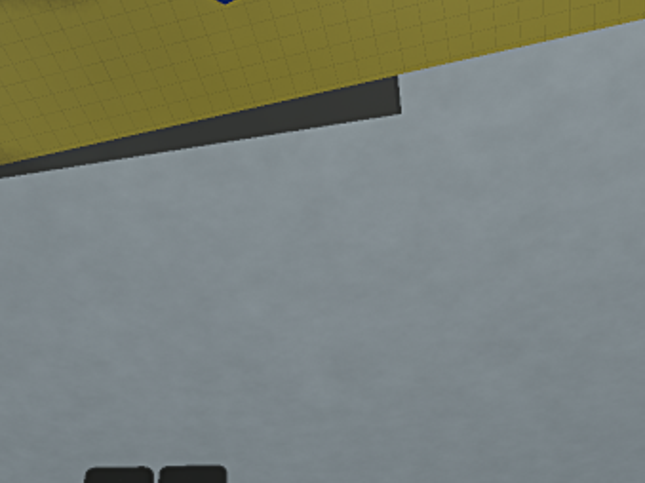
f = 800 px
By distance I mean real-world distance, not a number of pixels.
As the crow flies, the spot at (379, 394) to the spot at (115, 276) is 0.664 metres.
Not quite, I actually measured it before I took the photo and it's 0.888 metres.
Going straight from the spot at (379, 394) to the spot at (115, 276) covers 0.888 metres.
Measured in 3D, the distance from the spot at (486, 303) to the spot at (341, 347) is 0.404 metres.
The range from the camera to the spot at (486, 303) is 2.107 metres.
